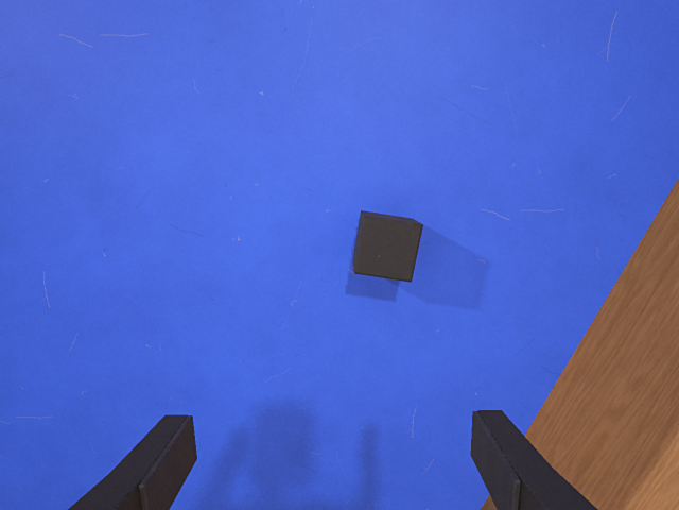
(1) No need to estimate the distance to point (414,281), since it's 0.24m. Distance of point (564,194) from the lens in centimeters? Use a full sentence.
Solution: The camera sees point (564,194) at a depth of 22.6 centimetres.
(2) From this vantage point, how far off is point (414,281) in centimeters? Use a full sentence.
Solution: The distance from the camera to point (414,281) is 24 centimetres.
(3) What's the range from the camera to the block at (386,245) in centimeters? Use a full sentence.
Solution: Measured from the camera, the block at (386,245) is 19.9 centimetres away.
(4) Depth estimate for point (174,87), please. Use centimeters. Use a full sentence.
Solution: The camera sees point (174,87) at a depth of 21.5 centimetres.
